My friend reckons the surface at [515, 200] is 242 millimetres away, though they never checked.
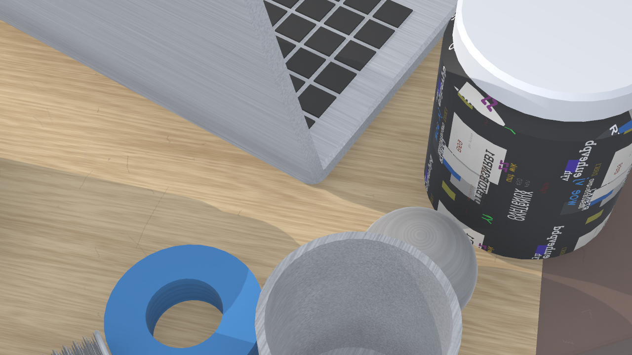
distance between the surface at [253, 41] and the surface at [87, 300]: 152 millimetres
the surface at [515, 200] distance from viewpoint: 350 millimetres
